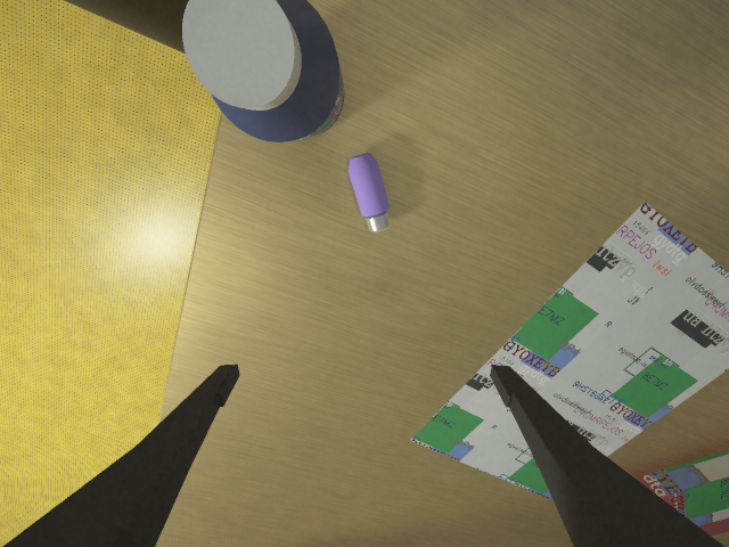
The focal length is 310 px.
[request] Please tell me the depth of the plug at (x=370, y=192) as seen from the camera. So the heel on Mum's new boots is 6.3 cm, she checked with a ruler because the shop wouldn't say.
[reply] 20.3 cm.
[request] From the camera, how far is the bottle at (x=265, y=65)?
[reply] 8.8 cm.
